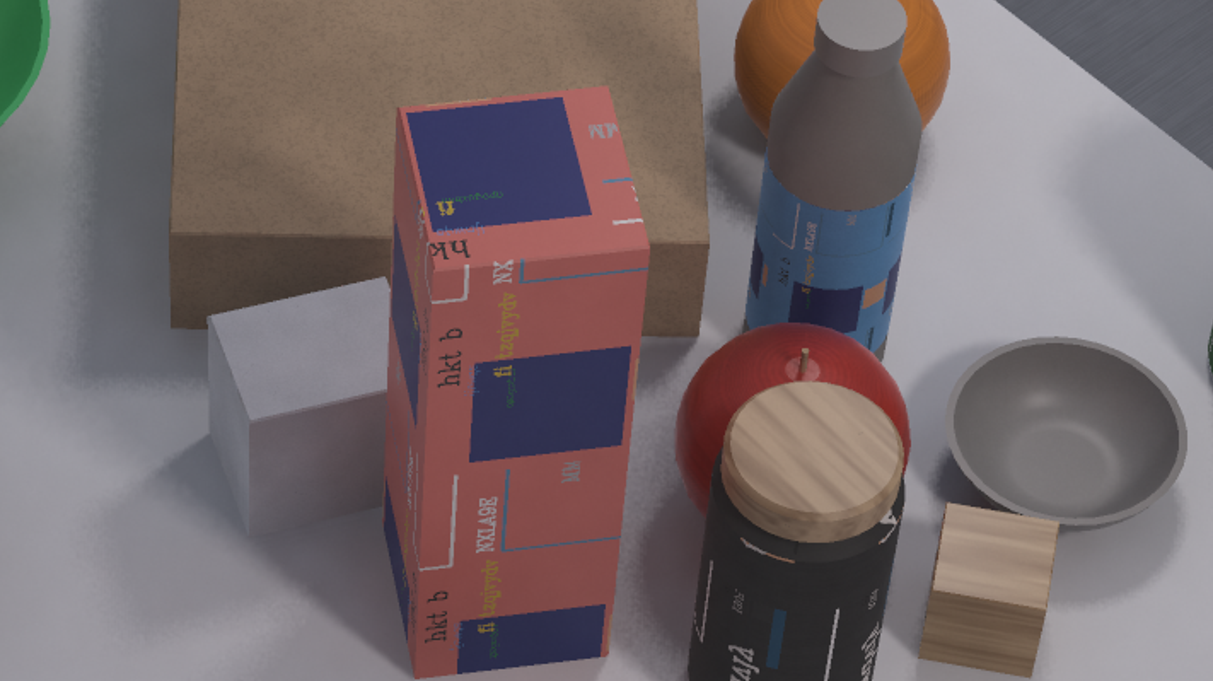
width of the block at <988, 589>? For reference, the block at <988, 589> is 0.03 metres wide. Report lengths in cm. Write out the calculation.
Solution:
Real span ≈ 3.0 cm, as given
There's nothing to calculate: the width is 3.0 cm.
